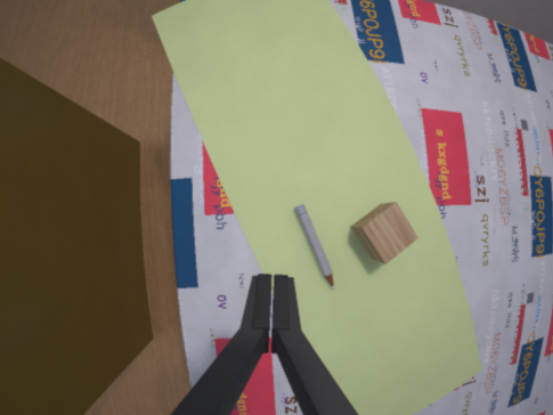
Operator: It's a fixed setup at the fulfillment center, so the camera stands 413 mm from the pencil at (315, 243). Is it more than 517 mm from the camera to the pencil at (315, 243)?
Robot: nope
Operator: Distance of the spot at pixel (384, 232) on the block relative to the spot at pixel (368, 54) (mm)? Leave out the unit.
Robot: 292
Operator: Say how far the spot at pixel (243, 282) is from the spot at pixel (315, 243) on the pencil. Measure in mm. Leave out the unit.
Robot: 116
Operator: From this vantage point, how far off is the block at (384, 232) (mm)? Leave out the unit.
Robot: 372
